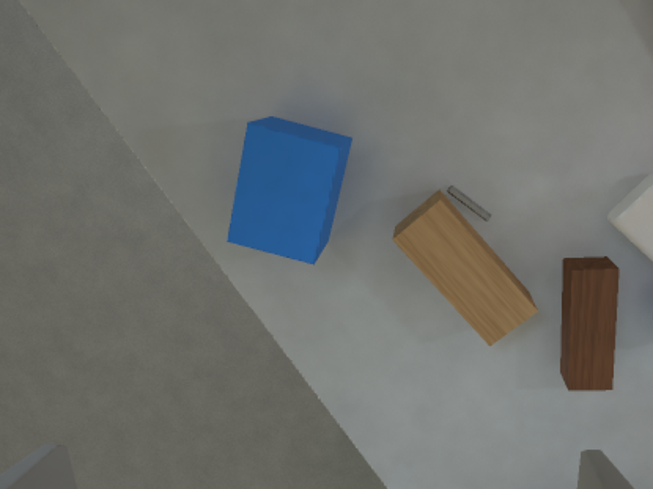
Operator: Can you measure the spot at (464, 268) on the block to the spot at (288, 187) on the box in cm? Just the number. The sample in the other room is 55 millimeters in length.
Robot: 11.5
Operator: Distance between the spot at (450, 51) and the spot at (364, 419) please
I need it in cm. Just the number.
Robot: 26.5
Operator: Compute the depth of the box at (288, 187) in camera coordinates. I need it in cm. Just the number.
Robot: 30.1
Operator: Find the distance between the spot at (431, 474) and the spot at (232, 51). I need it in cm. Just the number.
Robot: 33.2
